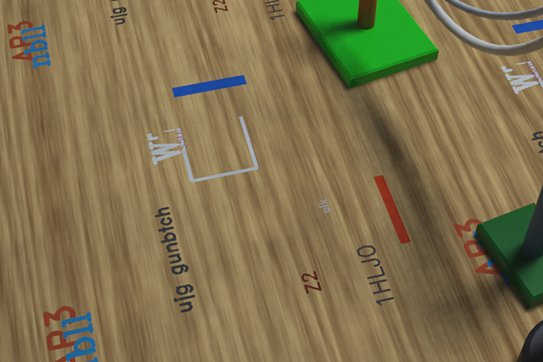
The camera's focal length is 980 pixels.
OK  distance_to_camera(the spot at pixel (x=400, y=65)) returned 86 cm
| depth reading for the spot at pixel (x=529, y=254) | 72.7 cm |
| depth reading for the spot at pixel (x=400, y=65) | 86 cm |
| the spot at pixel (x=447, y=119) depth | 83.3 cm |
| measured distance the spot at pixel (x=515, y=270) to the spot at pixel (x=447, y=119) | 16.6 cm |
